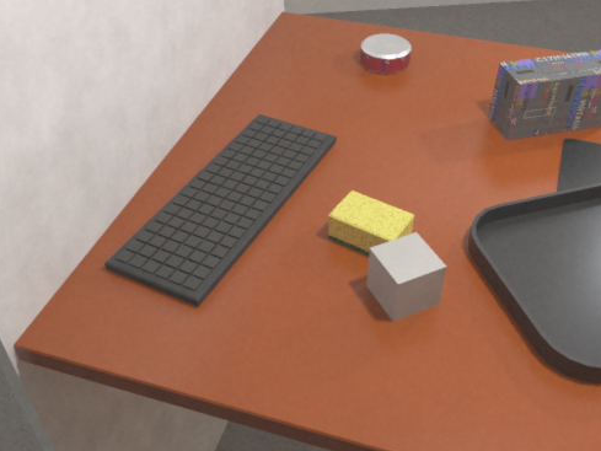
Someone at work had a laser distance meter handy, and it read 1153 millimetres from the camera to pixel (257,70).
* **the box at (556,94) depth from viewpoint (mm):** 958
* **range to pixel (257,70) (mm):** 1153
